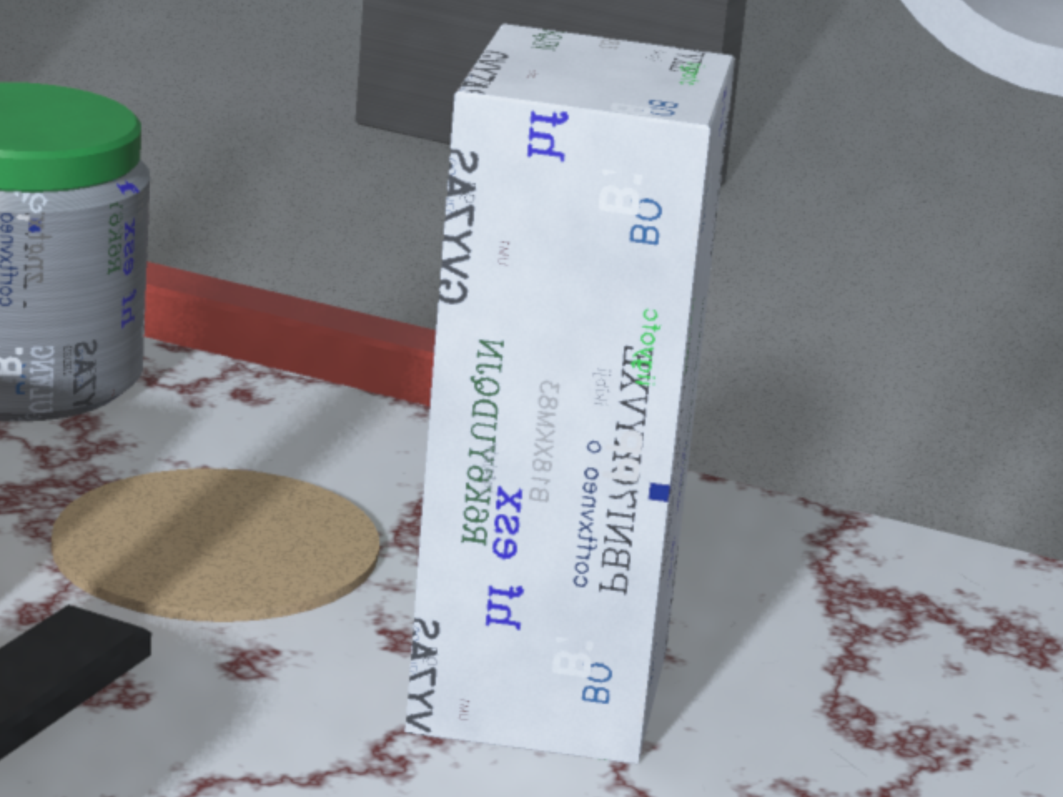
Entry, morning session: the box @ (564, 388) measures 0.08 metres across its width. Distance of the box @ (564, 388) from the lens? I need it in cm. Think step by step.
Physical size: about 8.0 cm (given)
Endpoints: (432, 378), (693, 408)
Size in the image = sqrt((693 - 432)^2 + (408 - 378)^2) = 263 px
Focal length: about 2780 px
Distance from the camera = focal length * physical size / size in the image = 2780 * 8.0 / 263 = 84.6 cm
